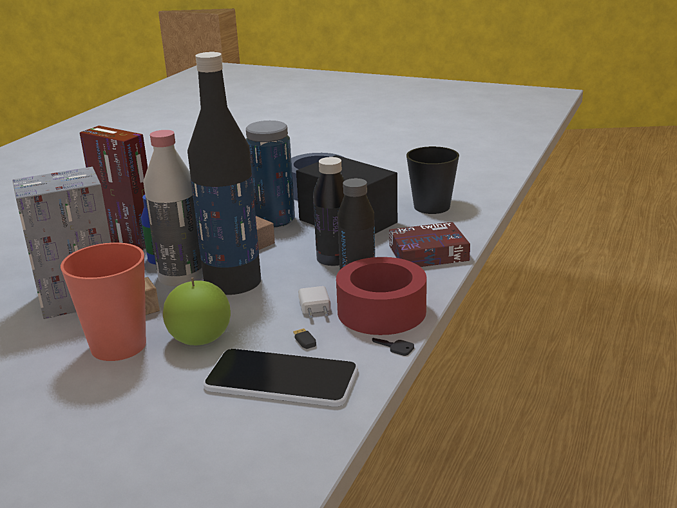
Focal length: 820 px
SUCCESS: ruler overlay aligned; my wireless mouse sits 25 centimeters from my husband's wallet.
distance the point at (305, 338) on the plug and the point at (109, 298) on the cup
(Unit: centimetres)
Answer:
approximately 22.2 centimeters
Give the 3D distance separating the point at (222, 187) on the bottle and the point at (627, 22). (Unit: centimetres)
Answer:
approximately 317.8 centimeters
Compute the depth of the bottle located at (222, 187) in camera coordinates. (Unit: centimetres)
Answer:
approximately 99.7 centimeters
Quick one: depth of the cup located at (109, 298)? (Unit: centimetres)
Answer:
approximately 88.8 centimeters
